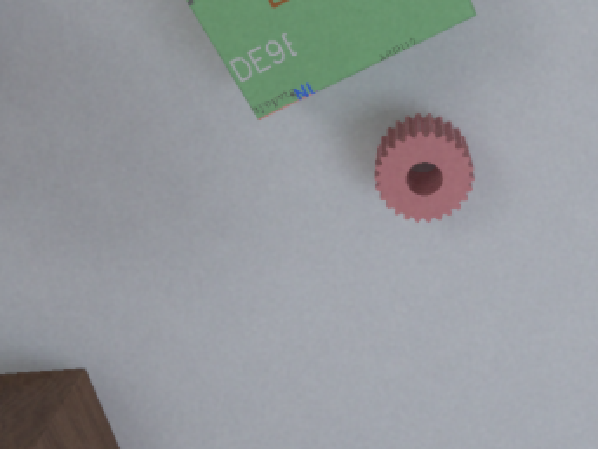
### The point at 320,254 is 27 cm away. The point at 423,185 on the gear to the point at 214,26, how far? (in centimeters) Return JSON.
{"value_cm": 10}

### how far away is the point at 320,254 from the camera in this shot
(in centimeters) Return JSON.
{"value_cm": 27}

